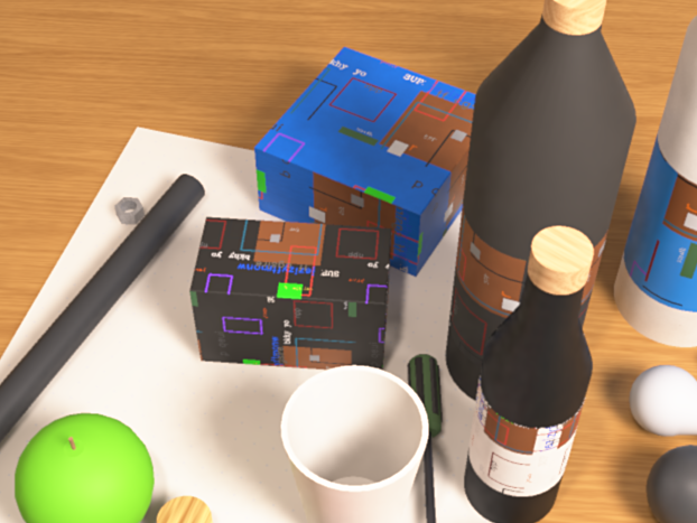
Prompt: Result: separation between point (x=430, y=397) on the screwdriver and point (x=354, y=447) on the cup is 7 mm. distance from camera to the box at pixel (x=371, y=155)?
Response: 84 cm.

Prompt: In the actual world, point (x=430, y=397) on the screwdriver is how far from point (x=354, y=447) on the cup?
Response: About 7 cm, going by the photo. Is 7 mm a typo?

